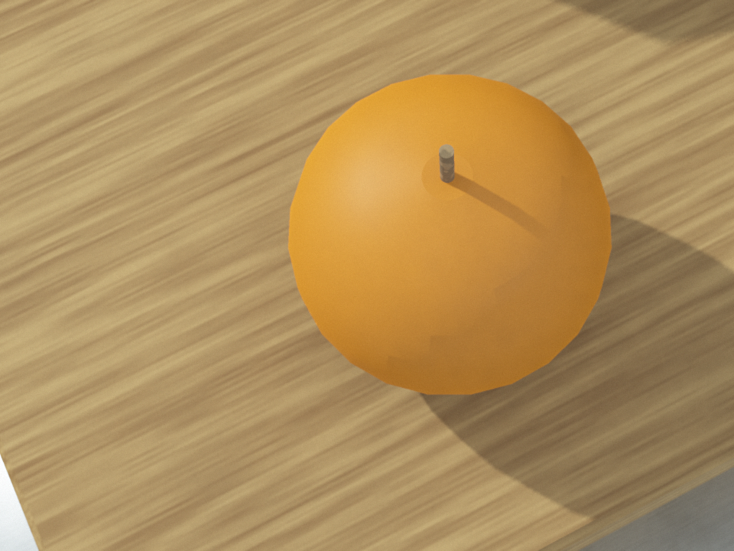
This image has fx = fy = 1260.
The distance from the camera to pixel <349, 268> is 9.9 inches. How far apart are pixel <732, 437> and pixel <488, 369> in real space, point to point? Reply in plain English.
I get 2.8 inches.
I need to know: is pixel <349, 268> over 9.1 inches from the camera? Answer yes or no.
Yes
